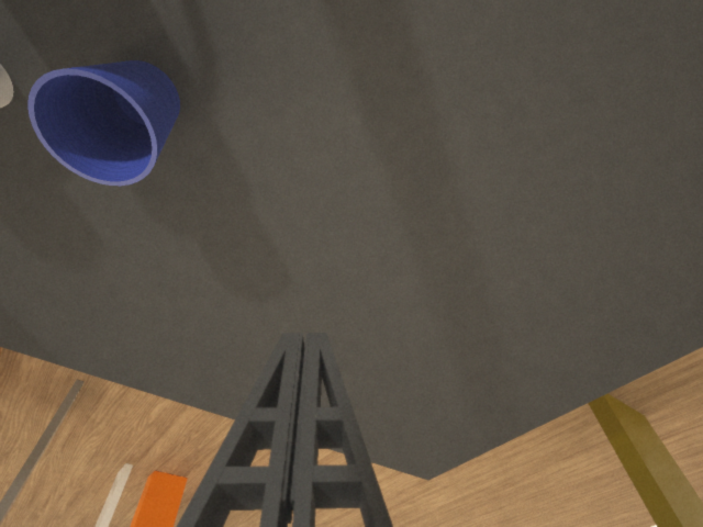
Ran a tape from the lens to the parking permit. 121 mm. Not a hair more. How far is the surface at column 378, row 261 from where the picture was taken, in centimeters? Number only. 38.8
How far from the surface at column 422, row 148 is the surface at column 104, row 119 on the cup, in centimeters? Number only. 24
